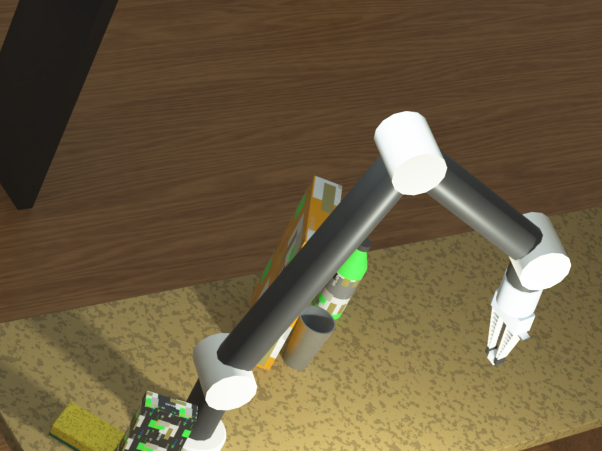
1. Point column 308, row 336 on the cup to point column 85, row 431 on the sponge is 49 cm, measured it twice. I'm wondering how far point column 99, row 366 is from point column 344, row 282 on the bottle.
Approx. 53 cm.
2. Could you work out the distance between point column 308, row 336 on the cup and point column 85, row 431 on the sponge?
49 cm.
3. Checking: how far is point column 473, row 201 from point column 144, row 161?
Approx. 195 cm.
